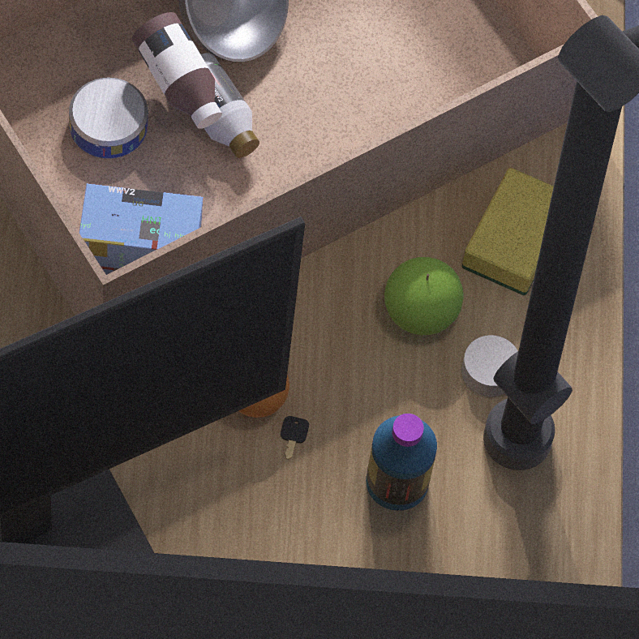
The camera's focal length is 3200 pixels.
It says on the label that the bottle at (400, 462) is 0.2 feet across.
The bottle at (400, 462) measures 0.2 feet across.
